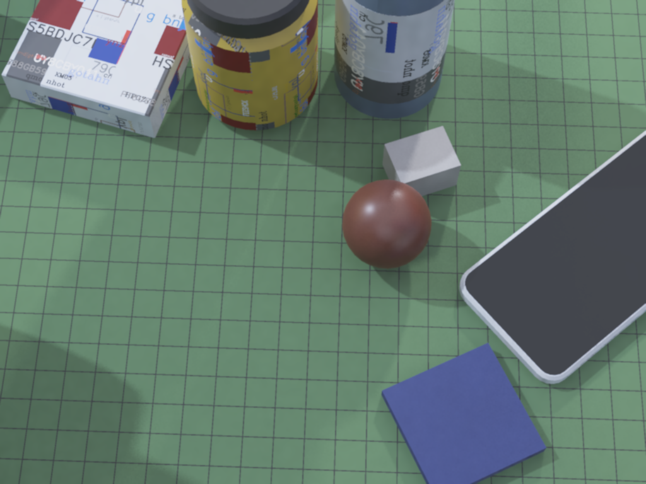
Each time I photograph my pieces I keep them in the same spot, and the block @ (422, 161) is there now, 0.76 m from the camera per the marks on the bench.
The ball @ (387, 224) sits 0.714 m from the camera.
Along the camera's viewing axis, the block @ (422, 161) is 0.76 m out.
